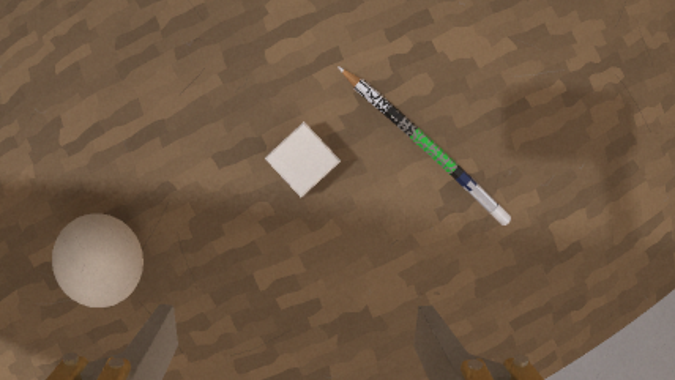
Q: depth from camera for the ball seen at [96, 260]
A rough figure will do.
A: The camera sees the ball seen at [96, 260] at a depth of 21 centimeters.
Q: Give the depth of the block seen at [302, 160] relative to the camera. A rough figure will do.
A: The camera sees the block seen at [302, 160] at a depth of 23 centimeters.
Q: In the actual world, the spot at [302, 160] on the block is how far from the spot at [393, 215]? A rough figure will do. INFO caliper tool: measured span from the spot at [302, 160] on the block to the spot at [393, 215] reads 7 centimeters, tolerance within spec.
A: The 3D distance between the spot at [302, 160] on the block and the spot at [393, 215] comes to 7 centimeters.
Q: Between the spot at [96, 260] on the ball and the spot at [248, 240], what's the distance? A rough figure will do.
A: The direct distance between the spot at [96, 260] on the ball and the spot at [248, 240] works out to 9 centimeters.
